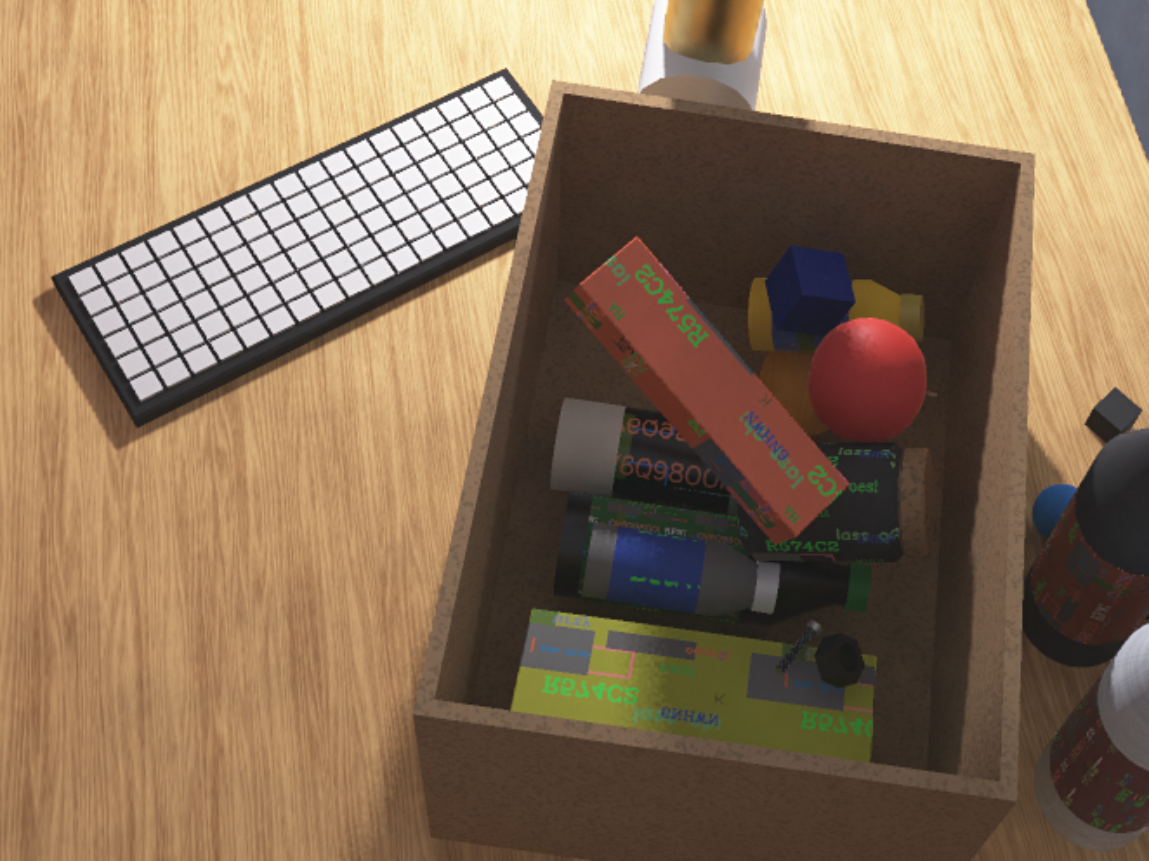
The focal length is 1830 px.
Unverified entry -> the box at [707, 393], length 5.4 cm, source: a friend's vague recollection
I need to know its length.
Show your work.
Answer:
Distance from the camera ≈ 101.4 cm
Edges: (600, 268), (815, 518)
Apparent size = √((815 − 600)² + (518 − 268)²) = 330 px
Real size = distance from the camera × apparent size / focal length = 101.4 × 330 / 1830 = 18.3 cm
